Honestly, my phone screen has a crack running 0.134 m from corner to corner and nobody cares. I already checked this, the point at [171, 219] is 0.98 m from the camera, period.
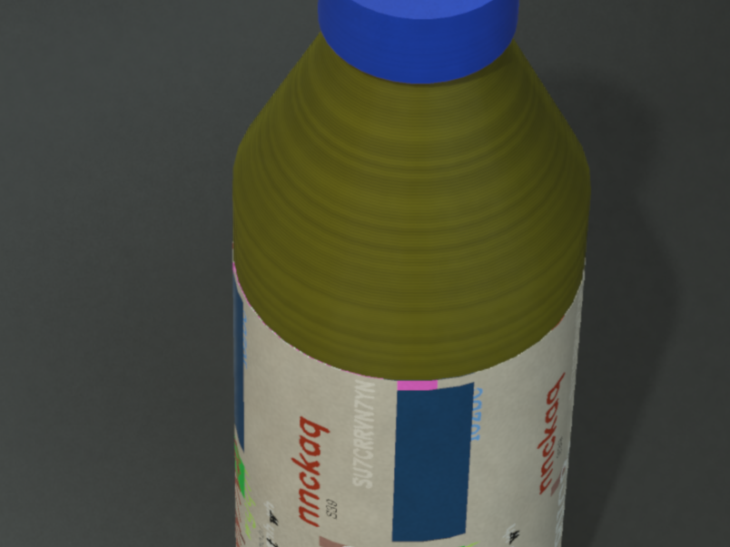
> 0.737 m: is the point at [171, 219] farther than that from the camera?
Yes.
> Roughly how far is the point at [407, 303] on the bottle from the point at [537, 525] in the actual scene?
0.092 m.
